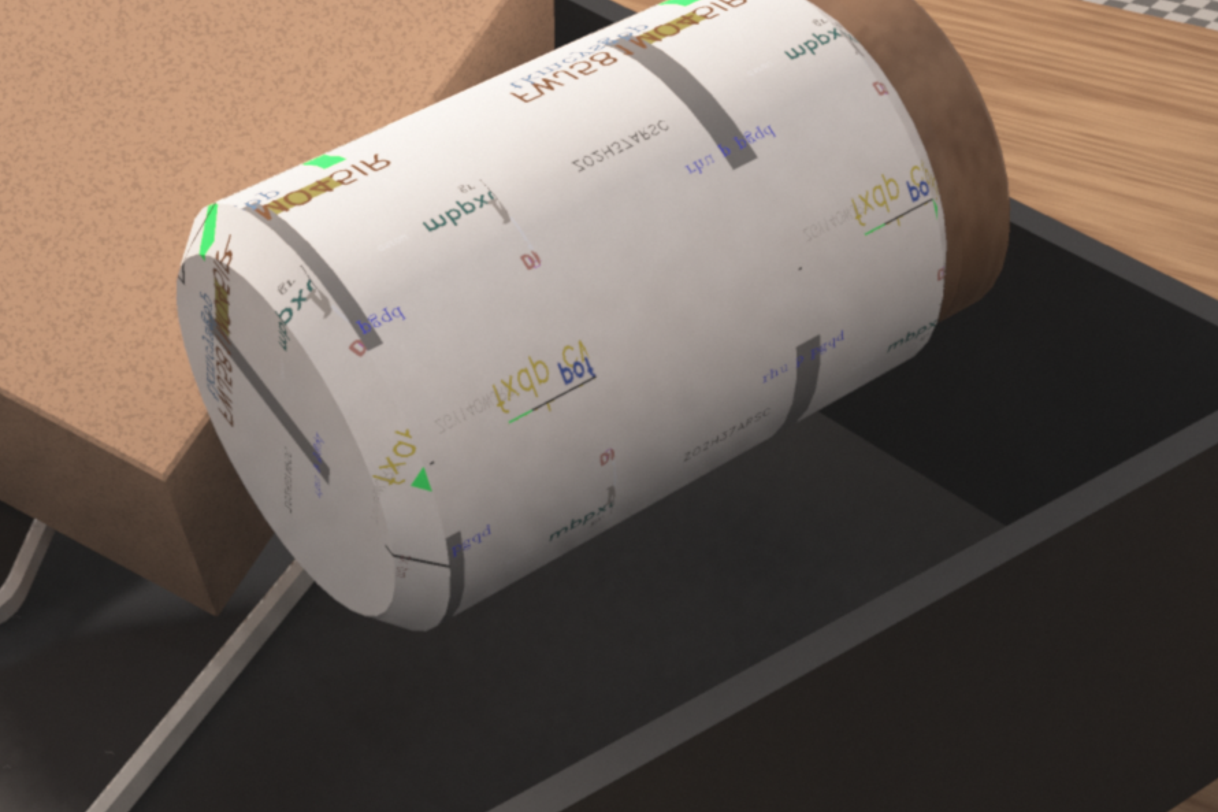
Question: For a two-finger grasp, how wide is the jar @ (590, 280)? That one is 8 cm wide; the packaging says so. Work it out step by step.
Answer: True span ~ 8.0 cm (given)
So the width is 8.0 cm.
